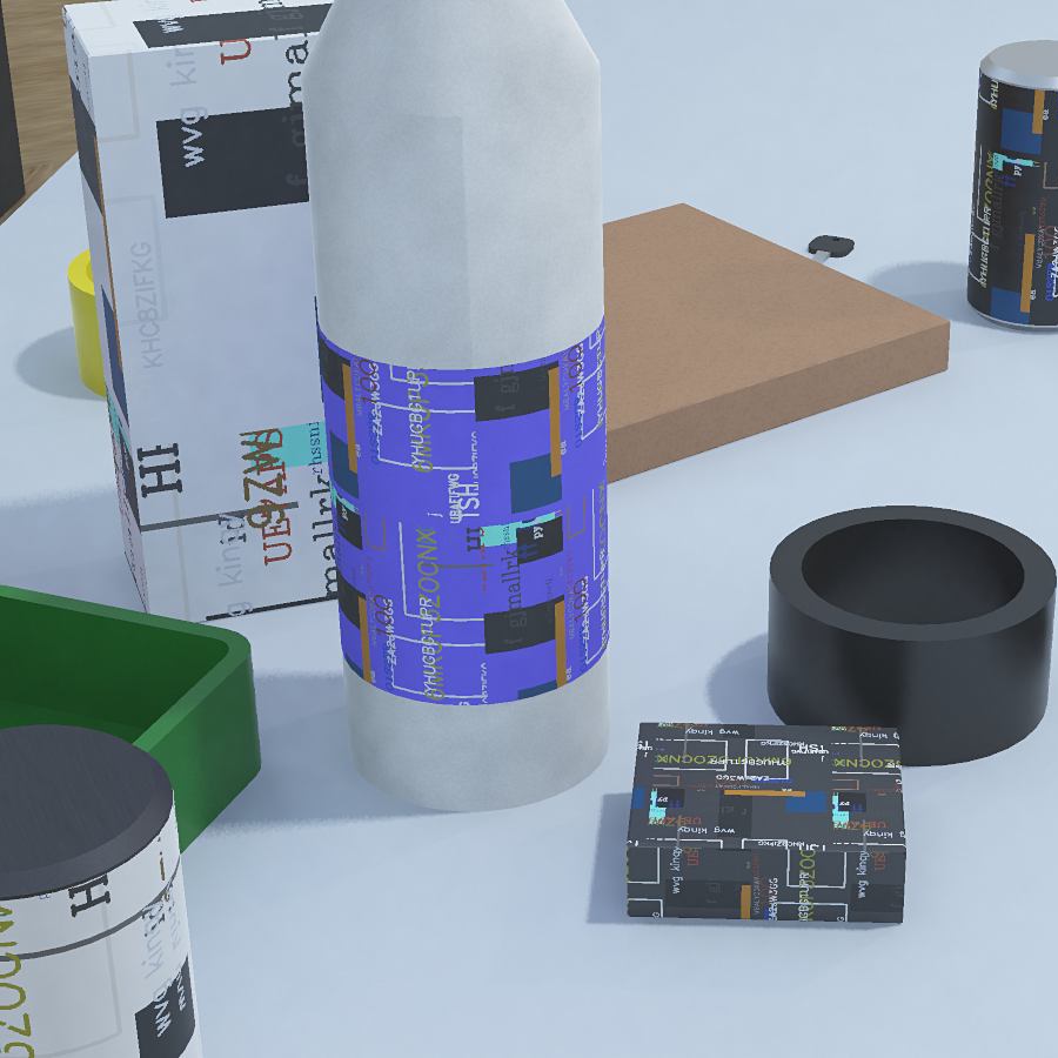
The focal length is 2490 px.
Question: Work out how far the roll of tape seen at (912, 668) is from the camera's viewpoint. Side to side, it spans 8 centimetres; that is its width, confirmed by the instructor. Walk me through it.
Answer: Actual span = 8.0 cm (your figure)
Edge pixels: (768, 633), (1051, 638)
Span in pixels = √((1051 - 768)² + (638 - 633)²) = 283 px
Depth = focal length · actual span / span in pixels = 2490 · 8.0 / 283 = 70.4 cm
